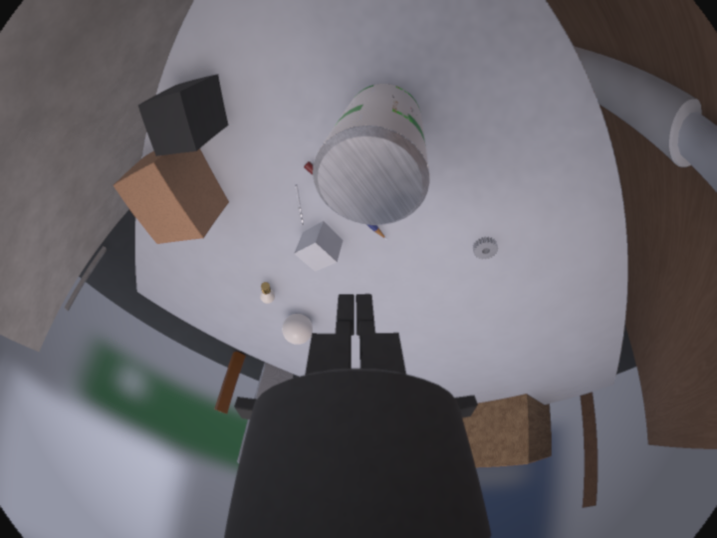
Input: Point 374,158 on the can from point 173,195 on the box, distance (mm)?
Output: As the crow flies, point 374,158 on the can to point 173,195 on the box is 232 mm.
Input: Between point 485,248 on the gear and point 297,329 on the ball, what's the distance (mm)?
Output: The segment joining point 485,248 on the gear and point 297,329 on the ball has a length of 362 mm.
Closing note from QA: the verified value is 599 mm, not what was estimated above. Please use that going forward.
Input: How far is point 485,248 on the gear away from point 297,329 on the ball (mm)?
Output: In the real scene, point 485,248 on the gear and point 297,329 on the ball are separated by 599 mm, point to point.
